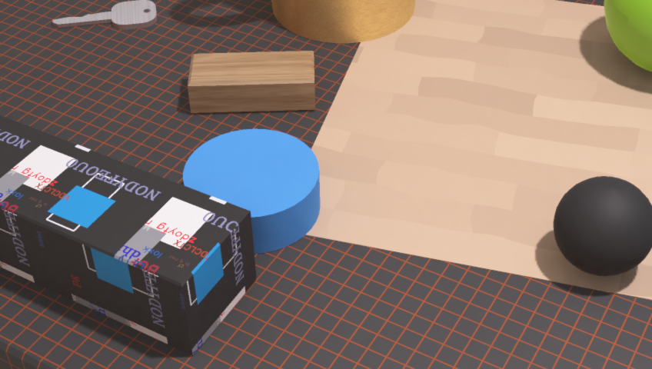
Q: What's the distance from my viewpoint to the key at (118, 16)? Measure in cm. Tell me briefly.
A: The depth is 55.3 cm.
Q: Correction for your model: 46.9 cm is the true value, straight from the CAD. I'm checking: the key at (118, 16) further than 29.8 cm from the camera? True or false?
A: true
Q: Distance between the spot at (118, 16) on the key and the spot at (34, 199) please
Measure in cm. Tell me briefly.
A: 16.6 cm
